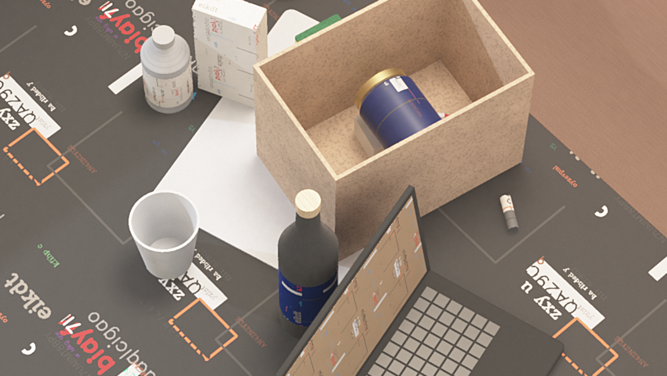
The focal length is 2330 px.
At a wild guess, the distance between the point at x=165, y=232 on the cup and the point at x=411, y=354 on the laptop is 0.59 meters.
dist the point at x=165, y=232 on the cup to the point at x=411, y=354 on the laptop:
0.37 meters
